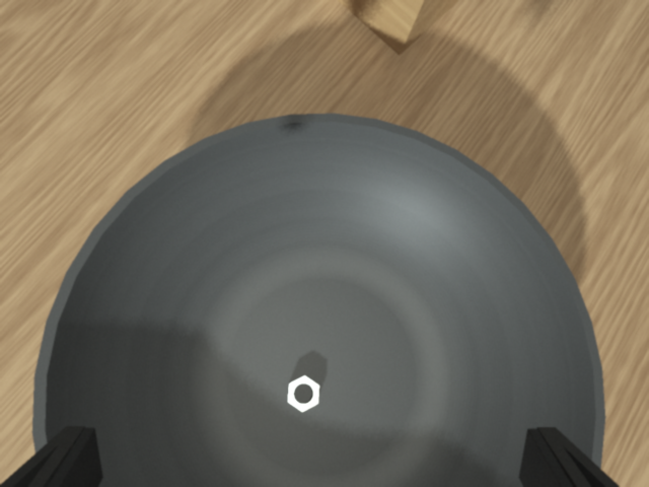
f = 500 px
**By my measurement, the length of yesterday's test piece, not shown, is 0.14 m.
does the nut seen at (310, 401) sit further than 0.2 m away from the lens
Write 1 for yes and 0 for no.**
0

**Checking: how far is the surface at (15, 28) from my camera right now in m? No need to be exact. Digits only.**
0.19

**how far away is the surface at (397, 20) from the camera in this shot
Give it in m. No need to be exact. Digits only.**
0.2

